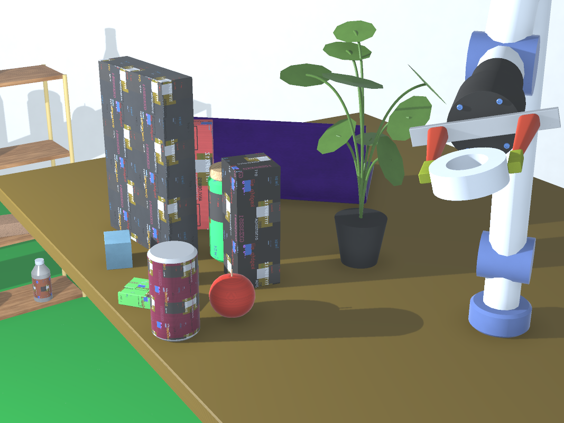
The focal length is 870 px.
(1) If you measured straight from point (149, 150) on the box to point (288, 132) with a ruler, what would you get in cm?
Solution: 26.8cm
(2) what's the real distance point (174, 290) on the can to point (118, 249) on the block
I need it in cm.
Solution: 25.8cm
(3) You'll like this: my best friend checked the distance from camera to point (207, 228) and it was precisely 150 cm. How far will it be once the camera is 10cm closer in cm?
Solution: 140cm
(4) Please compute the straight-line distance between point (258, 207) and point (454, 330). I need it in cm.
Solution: 32.5cm
